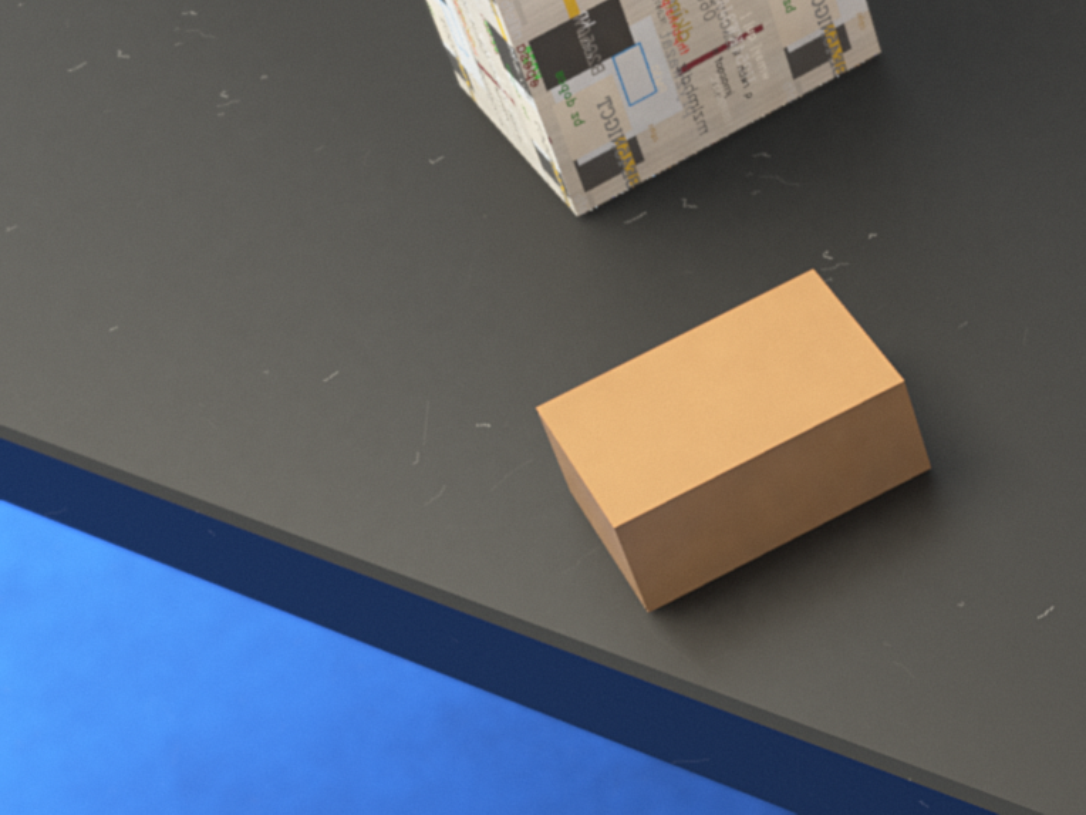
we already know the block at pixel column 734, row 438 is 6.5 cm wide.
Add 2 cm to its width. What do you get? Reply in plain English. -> Going by the figure you gave, it's 8.5 cm.
